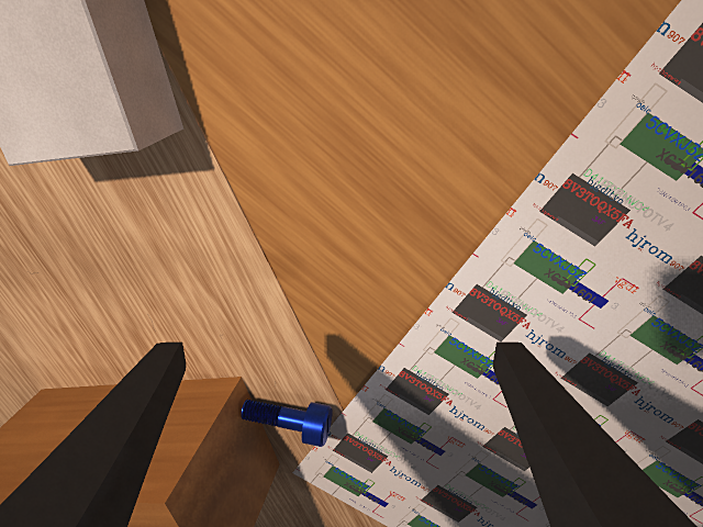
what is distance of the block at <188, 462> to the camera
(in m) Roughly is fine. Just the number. 0.2
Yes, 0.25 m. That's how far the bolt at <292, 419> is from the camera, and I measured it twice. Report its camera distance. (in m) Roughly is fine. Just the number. 0.25
